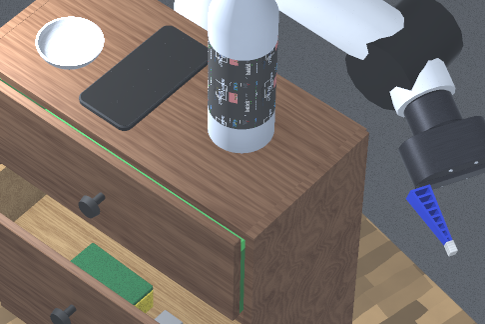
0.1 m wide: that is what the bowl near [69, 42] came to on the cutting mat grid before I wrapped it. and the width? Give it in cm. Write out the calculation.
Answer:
Actual span ≈ 10.0 cm (as stated)
No estimate is needed, so the answer is 10.0 cm.
